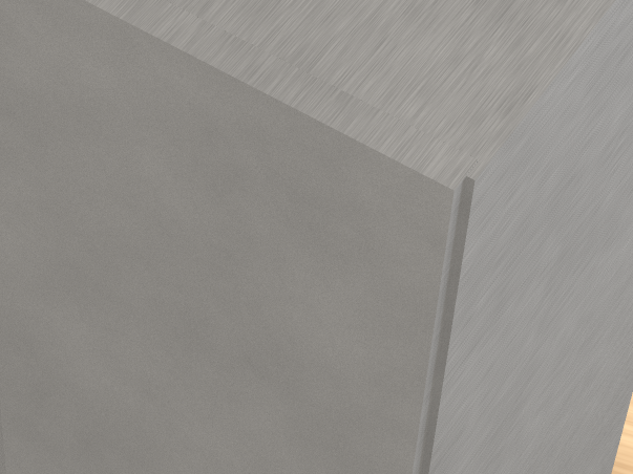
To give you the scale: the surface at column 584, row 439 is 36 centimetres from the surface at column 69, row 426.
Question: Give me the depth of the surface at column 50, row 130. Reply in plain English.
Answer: The depth is 128.8 centimetres.

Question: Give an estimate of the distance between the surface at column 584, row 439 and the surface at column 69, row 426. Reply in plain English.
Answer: Based on your figure, 36 centimetres.

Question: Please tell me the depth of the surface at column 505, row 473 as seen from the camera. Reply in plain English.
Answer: 150.3 centimetres.

